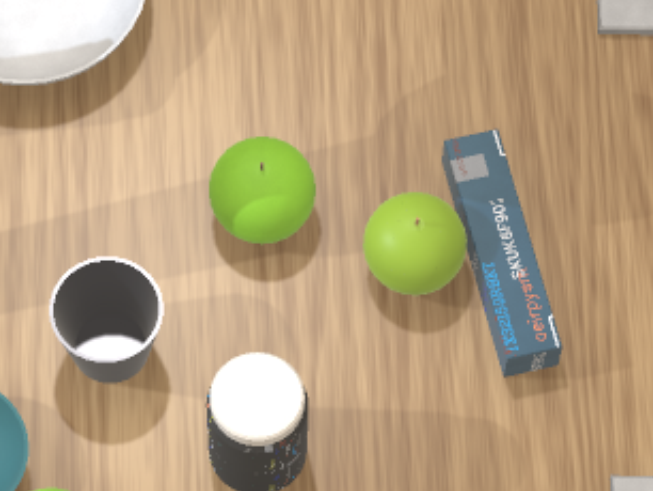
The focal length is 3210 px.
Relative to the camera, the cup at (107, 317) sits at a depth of 2.46 m.
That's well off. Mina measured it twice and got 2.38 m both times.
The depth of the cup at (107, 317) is 2.38 m.
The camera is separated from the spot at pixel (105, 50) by 2.44 m.
